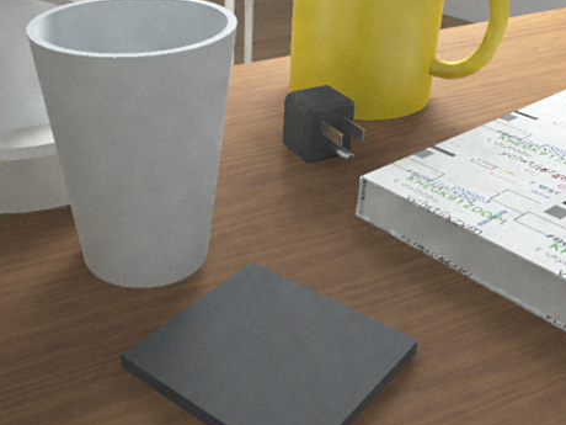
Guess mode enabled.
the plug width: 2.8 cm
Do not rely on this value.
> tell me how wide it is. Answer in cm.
It's about 3.9 cm across.
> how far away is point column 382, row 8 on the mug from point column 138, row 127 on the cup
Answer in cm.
I'd say 20.6 cm.
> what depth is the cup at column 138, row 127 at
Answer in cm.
The depth is 24.4 cm.
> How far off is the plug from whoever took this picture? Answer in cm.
About 36.6 cm from the camera.
